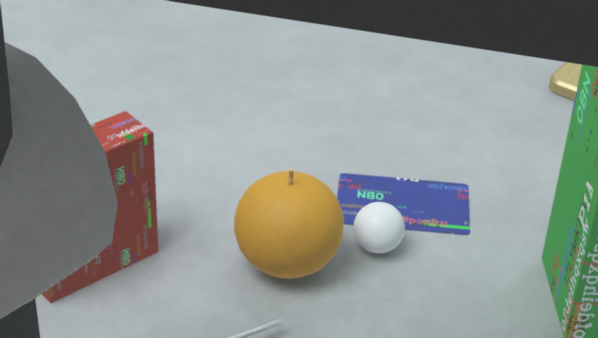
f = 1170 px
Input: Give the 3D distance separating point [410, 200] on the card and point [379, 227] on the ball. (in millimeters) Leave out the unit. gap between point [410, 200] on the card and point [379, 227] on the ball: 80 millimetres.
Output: 80
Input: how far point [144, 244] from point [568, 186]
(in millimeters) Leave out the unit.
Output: 286
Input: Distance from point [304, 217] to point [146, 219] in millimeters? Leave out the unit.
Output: 111
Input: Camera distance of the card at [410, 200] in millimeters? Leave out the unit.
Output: 872
